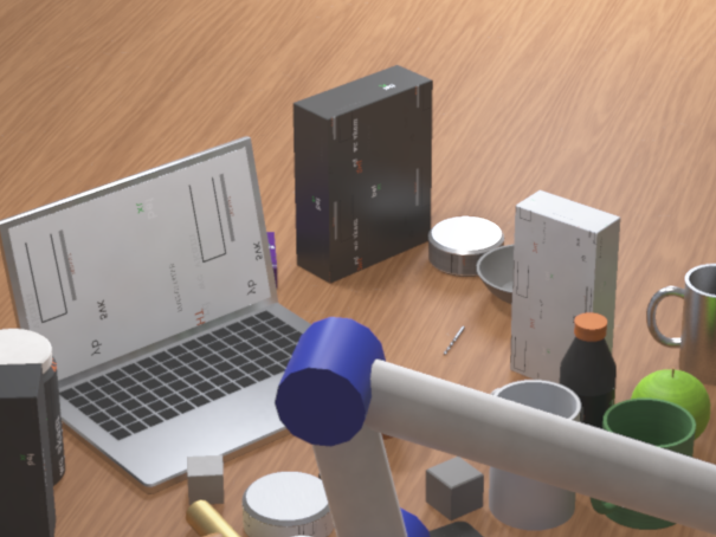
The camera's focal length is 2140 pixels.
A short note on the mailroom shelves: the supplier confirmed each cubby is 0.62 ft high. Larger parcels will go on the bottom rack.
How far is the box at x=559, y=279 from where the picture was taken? About 7 ft.
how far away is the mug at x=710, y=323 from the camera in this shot About 7.1 ft.
